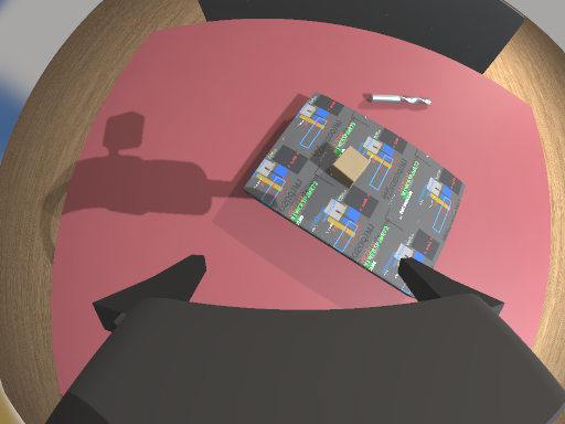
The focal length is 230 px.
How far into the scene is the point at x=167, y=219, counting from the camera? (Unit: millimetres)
240 millimeters
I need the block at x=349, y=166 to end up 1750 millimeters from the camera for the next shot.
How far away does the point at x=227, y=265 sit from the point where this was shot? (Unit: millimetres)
224 millimeters
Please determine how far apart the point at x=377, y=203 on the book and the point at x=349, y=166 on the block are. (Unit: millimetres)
47 millimeters
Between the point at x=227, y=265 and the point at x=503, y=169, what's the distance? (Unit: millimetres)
391 millimeters
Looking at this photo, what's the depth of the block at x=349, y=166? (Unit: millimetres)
187 millimeters
